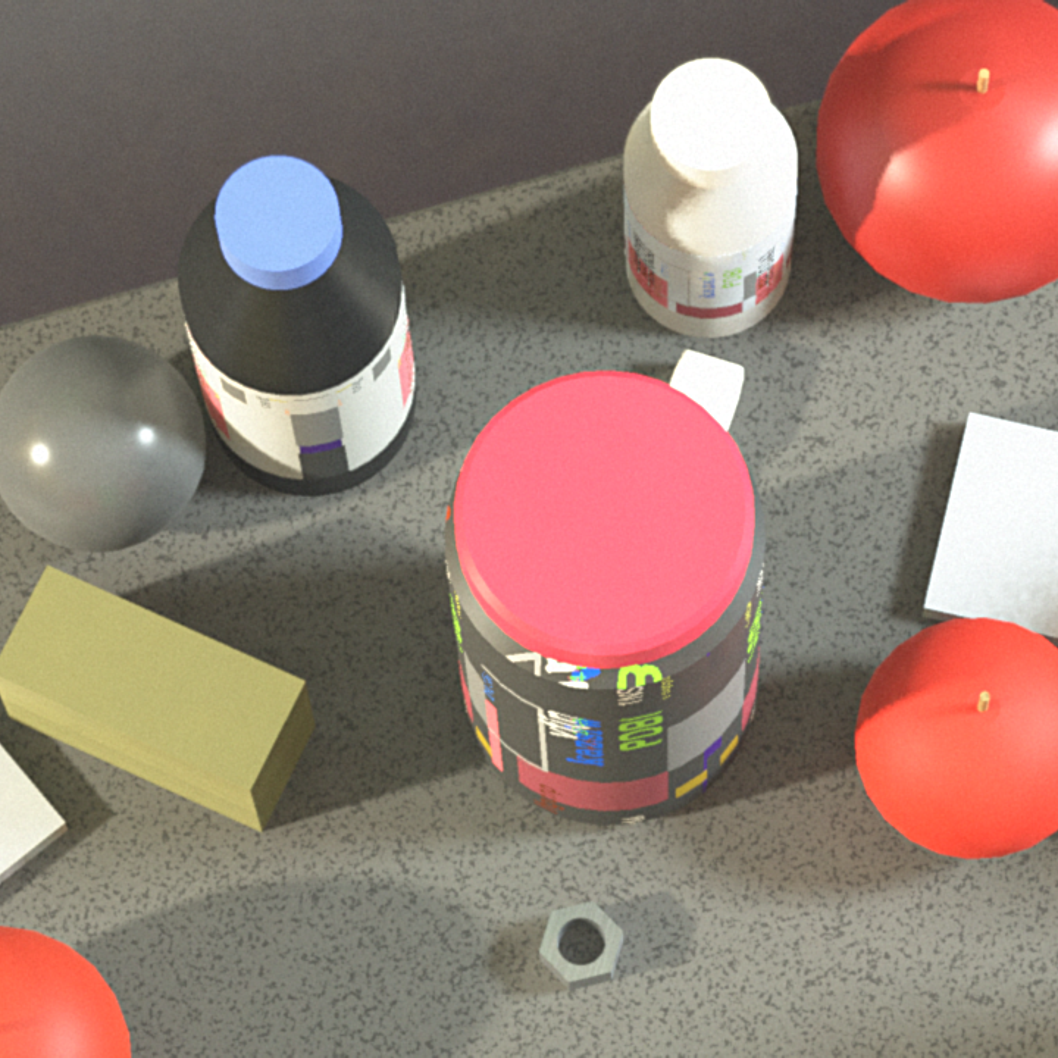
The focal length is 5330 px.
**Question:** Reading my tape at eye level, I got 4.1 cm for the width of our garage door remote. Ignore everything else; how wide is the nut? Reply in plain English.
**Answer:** In reality, the nut is 2 cm wide.

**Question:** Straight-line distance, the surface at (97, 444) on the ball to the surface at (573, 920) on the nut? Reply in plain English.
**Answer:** Measured in 3D, the distance from the surface at (97, 444) on the ball to the surface at (573, 920) on the nut is 17 cm.

